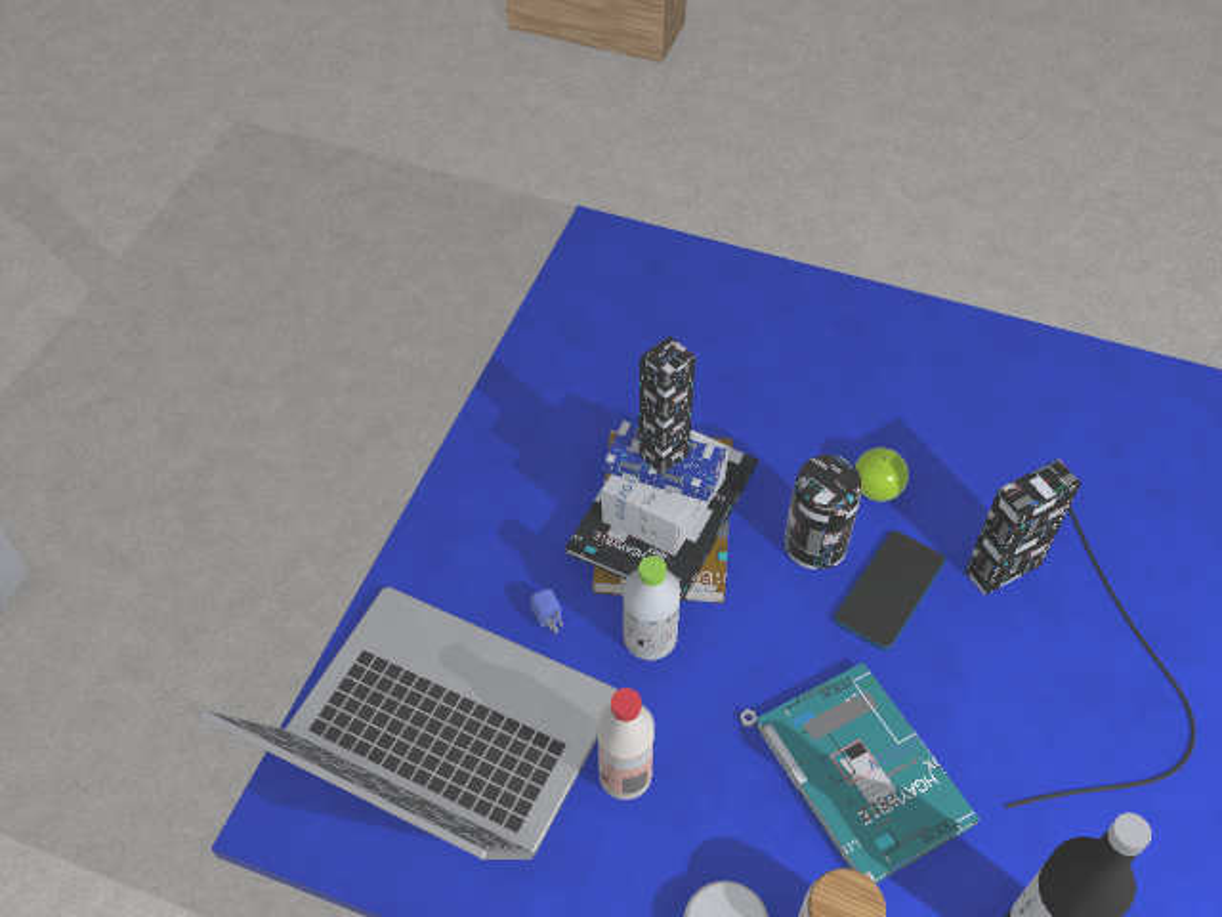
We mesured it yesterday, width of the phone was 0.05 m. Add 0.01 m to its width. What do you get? 0.06 m
